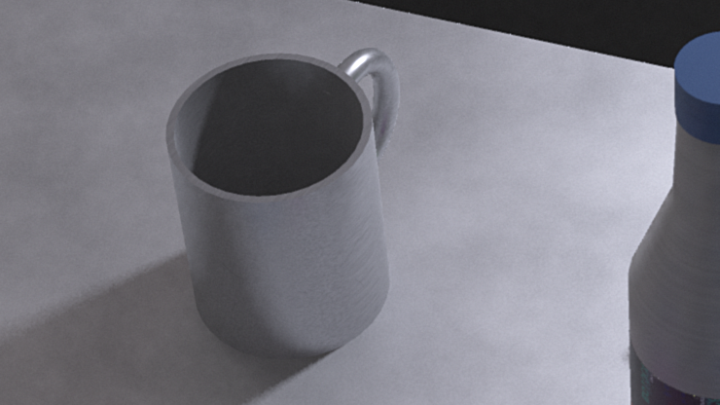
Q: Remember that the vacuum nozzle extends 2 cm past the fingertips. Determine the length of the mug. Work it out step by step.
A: Depth ≈ 113.5 cm
Opposite edges: (279, 53), (296, 358)
Apparent span = √((296 − 279)² + (358 − 53)²) = 305 px
Focal length ≈ 3090 px
Physical span = depth × apparent span ÷ focal length = 113.5 × 305 ÷ 3090 = 11.2 cm
